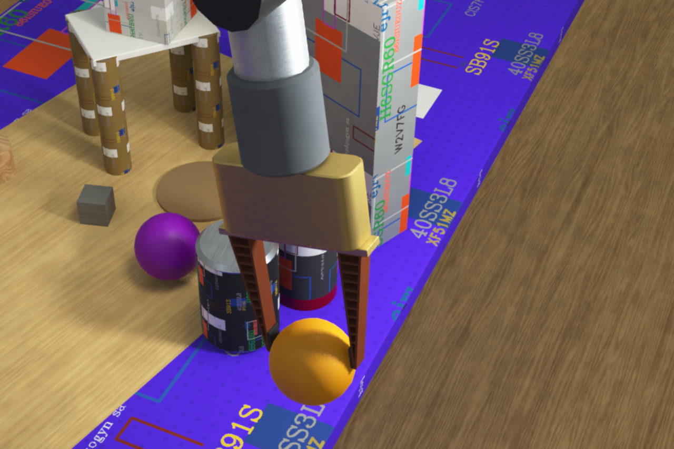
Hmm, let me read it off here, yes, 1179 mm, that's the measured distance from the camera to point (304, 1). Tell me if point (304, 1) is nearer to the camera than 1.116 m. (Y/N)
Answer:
N.
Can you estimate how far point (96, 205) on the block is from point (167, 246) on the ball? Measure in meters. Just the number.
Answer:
0.142
